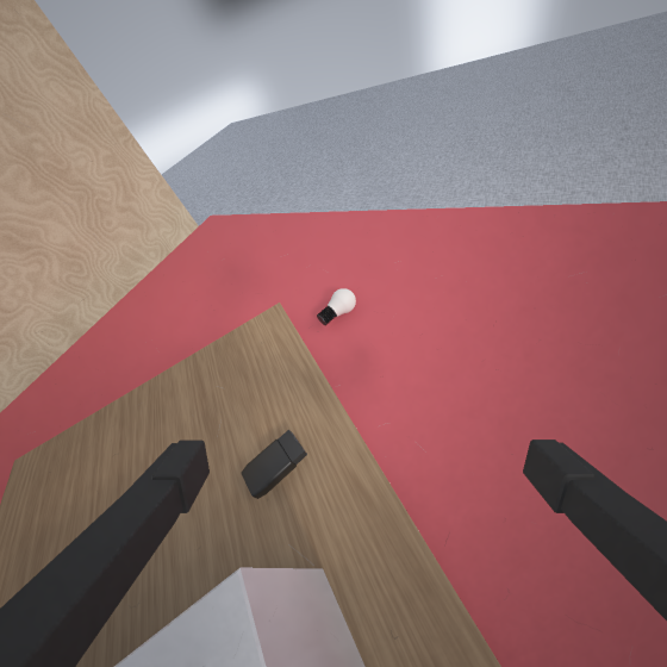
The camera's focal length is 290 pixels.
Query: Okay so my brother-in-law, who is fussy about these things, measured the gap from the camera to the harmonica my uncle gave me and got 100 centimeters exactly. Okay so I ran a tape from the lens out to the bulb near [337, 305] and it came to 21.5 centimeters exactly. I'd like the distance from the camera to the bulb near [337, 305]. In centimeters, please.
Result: 21.5 centimeters
